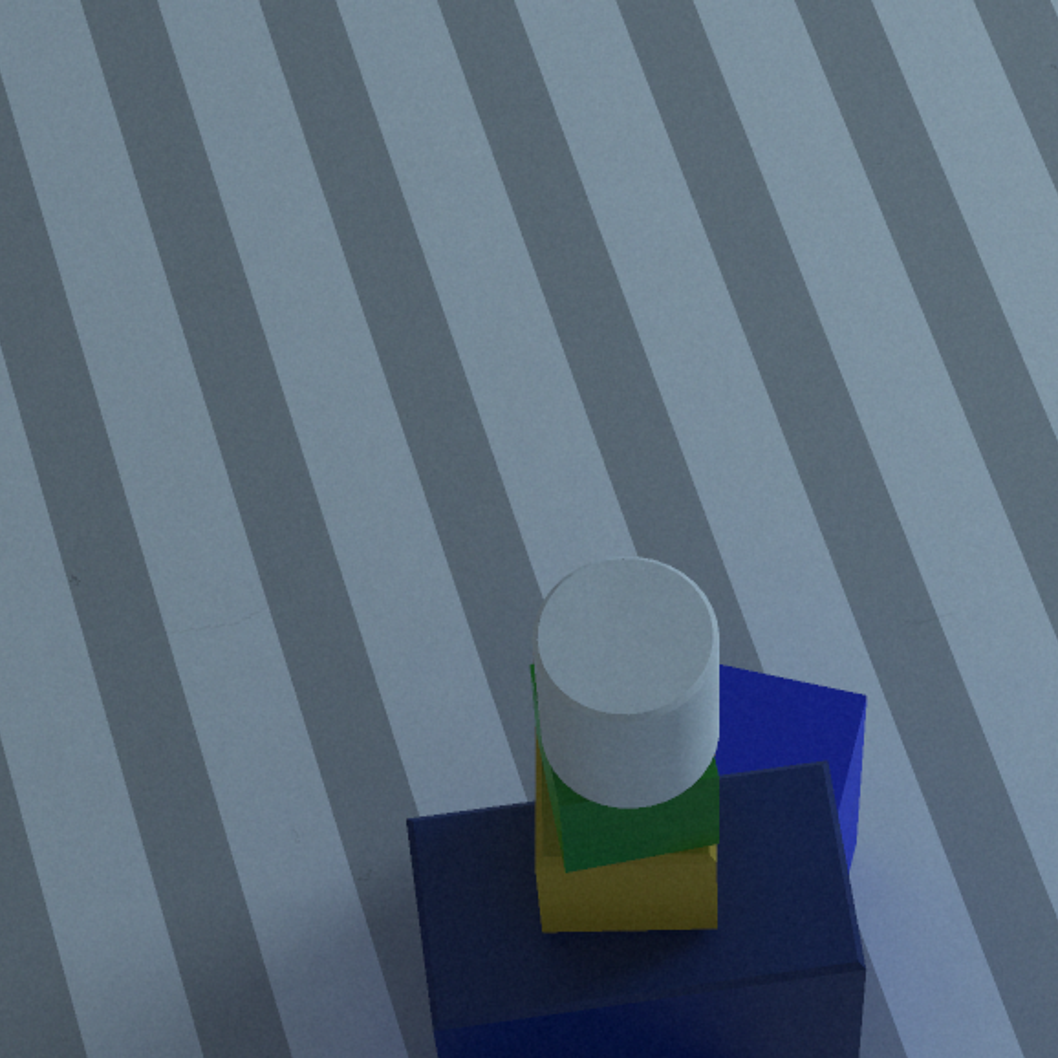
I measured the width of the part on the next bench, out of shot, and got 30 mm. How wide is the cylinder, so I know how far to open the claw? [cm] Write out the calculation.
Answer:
Distance ≈ 67.0 cm
Opposite edges: (537, 682), (718, 682)
Size in the image = 718 - 537 = 181 px
Focal length ≈ 3850 px
Real size = distance * size in the image / focal length = 67.0 * 181 / 3850 = 3.1 cm
